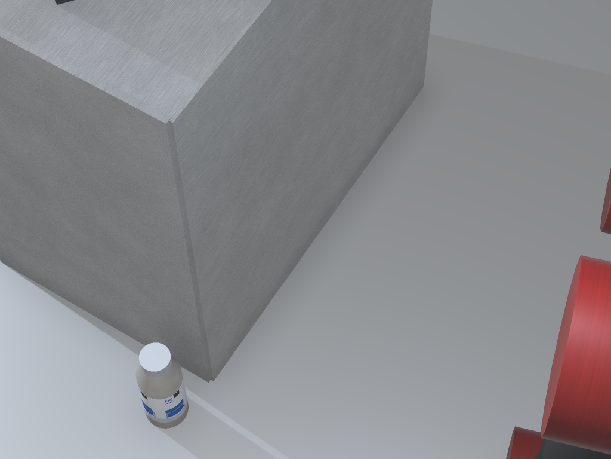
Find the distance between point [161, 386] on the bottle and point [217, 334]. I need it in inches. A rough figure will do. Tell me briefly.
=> Roughly 3 in in a straight line.
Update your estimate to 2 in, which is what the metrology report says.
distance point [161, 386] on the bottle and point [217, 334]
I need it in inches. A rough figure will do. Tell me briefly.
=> 2 in, as you mentioned.
